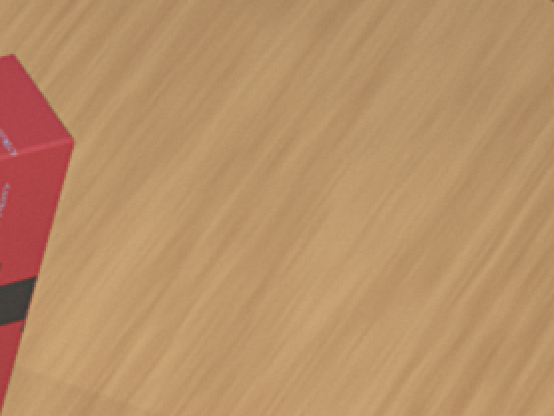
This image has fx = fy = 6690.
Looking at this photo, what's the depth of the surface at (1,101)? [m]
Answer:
1.42m.
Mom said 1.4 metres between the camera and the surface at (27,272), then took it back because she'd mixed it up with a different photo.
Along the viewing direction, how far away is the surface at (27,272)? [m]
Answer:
About 1.45m.
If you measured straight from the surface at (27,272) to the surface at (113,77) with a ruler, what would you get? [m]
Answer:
They're about 0.13m apart.
